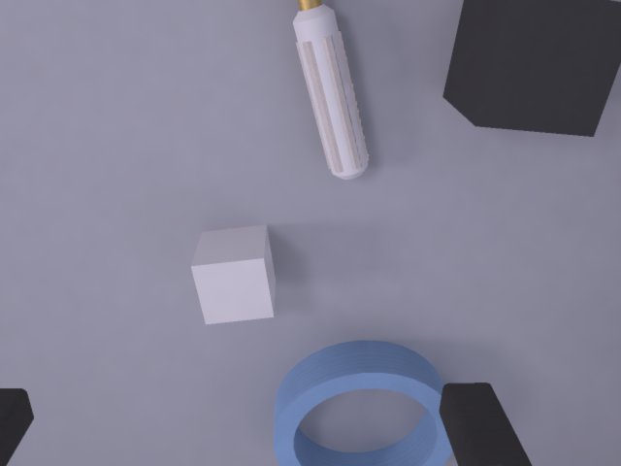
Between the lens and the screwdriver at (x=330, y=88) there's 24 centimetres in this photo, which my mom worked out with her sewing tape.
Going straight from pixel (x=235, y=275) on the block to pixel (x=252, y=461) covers 19.4 centimetres.
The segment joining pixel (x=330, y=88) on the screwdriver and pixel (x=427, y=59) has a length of 5.4 centimetres.
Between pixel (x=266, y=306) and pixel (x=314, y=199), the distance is 6.5 centimetres.
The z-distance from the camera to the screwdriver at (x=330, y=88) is 24 centimetres.
